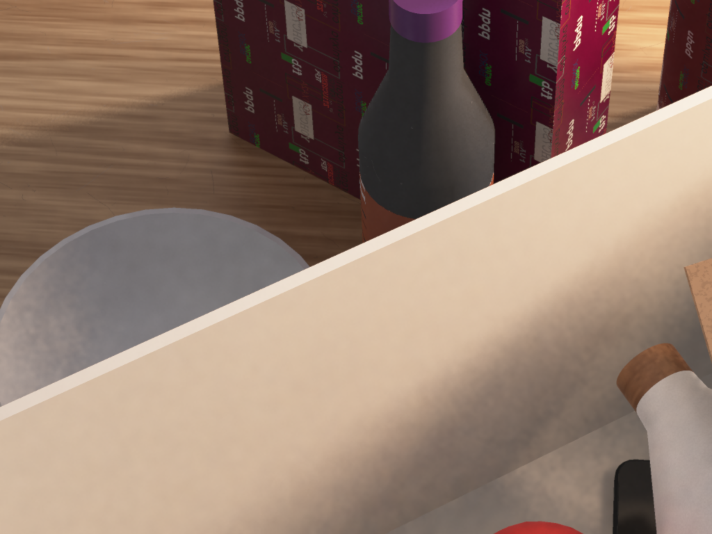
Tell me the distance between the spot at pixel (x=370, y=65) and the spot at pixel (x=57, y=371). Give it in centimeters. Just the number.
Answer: 20.8
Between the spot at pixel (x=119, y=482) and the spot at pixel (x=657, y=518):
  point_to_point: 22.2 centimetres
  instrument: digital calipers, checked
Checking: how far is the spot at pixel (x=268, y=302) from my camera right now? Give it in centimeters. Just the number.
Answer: 78.6
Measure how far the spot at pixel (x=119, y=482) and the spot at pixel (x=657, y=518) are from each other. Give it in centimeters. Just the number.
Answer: 22.2
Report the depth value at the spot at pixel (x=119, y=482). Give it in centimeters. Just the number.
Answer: 82.7
